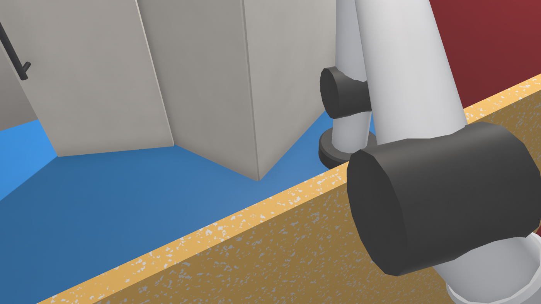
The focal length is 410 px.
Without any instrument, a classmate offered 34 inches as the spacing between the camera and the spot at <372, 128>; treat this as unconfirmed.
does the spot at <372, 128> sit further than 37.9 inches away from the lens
Nope.
